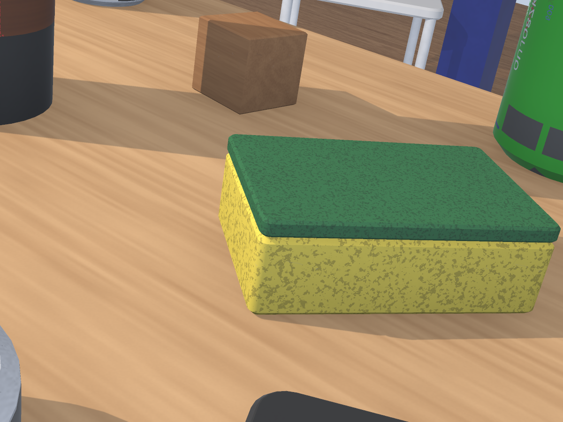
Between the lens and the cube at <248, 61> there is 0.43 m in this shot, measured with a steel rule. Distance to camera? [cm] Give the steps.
Distance: about 43.0 cm (your figure)
So the depth is 43.0 cm.
